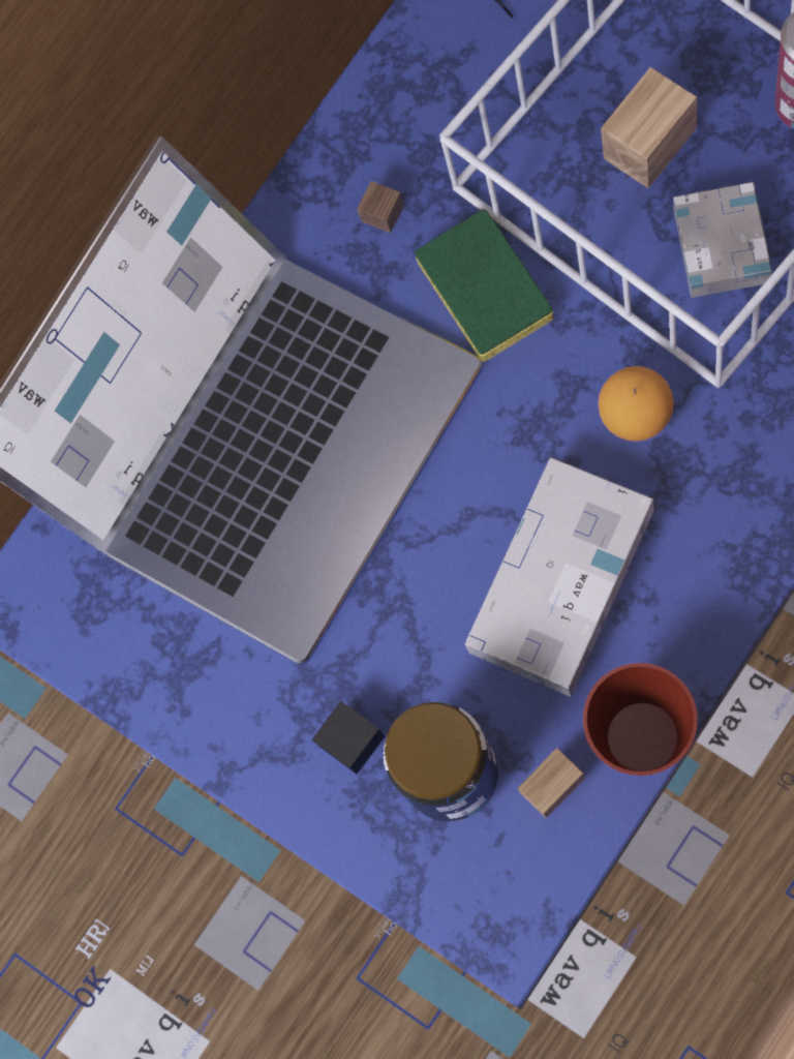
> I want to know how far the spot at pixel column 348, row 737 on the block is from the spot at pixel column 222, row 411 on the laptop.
0.32 m.
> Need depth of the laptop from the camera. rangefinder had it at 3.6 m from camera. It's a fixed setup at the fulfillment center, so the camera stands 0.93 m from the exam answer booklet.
3.6 m.
